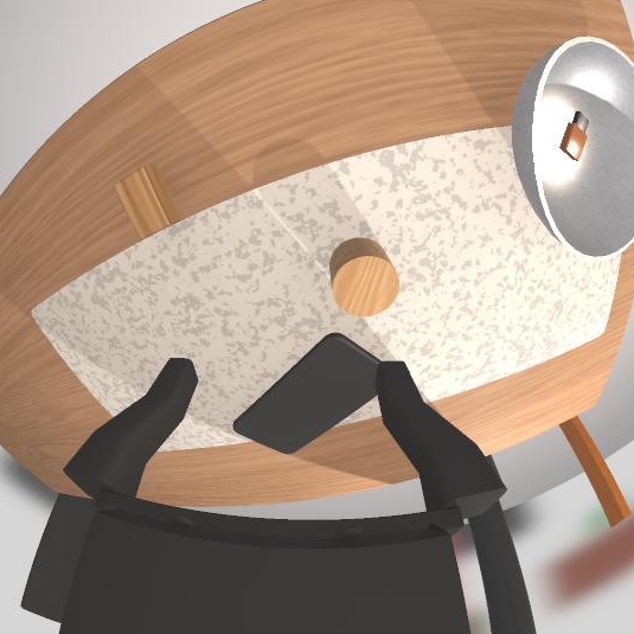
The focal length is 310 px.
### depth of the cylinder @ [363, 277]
16.6 centimetres

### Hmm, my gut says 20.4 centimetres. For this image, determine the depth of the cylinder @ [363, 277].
16.6 centimetres

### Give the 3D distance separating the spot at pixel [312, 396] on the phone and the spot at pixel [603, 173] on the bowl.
29.6 centimetres

